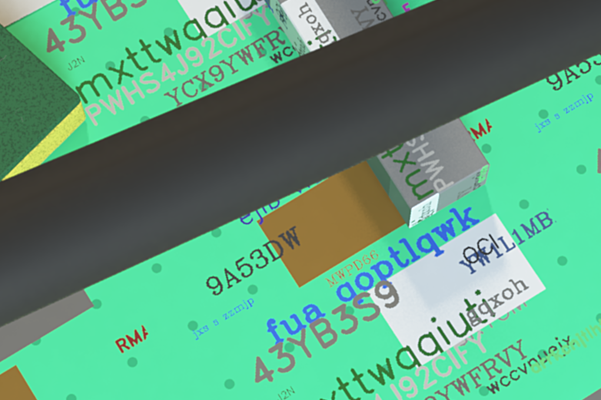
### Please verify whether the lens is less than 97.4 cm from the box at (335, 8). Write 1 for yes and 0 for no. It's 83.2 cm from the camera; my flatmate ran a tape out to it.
1

